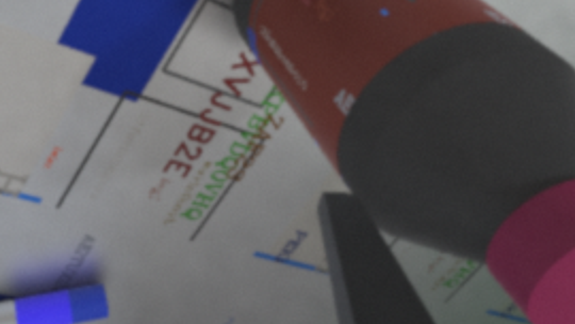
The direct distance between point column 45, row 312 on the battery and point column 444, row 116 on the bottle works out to 7.4in.
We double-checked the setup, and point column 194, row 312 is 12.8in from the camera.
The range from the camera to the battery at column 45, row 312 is 10.7in.
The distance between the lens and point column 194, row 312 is 12.8in.
